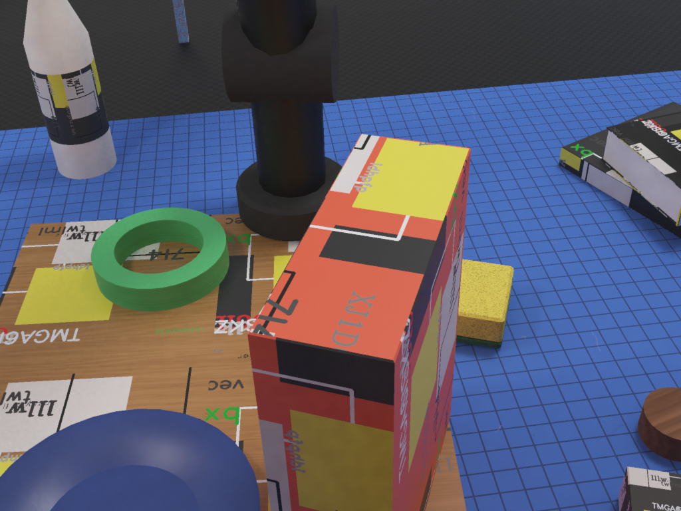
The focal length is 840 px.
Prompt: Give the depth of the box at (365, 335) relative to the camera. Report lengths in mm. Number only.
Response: 339

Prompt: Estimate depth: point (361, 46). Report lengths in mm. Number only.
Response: 3282

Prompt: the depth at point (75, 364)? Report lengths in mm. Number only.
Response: 638

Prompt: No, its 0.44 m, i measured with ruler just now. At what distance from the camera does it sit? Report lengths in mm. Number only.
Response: 440

